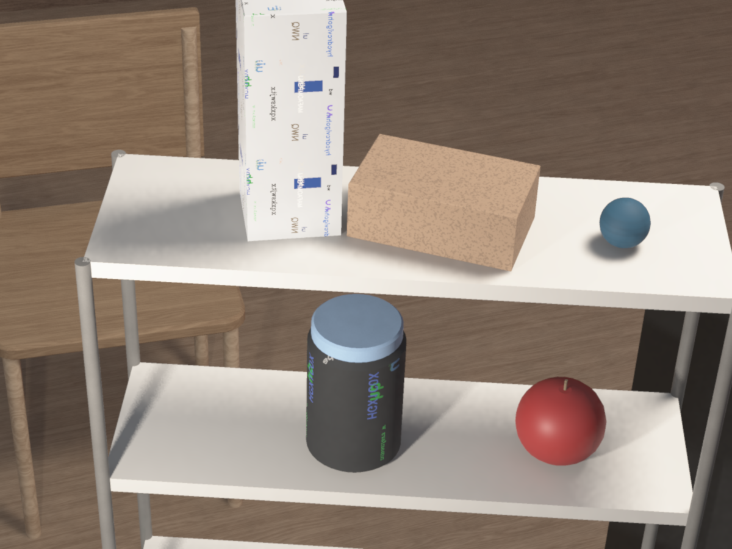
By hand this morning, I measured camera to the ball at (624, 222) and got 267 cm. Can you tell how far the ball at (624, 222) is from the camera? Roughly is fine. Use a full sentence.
The ball at (624, 222) is at a depth of 267 cm.
